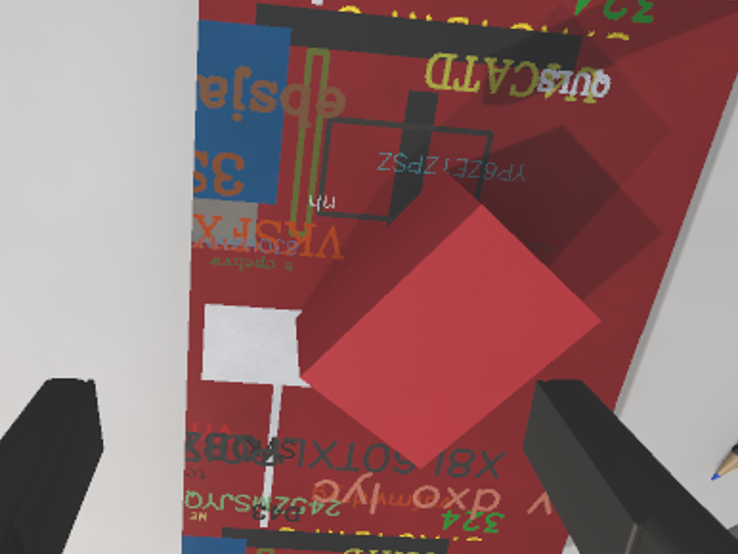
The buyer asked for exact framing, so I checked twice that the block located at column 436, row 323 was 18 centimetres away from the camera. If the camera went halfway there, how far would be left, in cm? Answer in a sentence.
That comes to 9 centimetres.
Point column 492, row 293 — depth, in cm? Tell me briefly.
17.8 centimetres from the camera.
